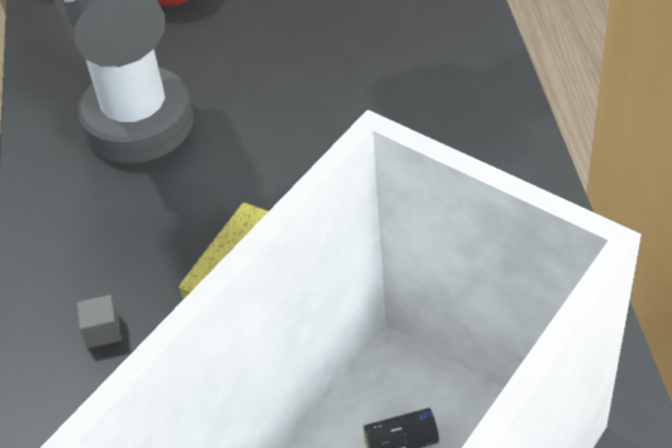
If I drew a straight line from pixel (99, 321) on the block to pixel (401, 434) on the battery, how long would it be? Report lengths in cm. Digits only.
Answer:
25.4
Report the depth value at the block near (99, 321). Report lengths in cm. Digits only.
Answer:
92.3
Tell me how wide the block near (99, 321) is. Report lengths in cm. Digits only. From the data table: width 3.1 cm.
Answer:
3.1
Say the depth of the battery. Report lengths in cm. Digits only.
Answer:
86.2
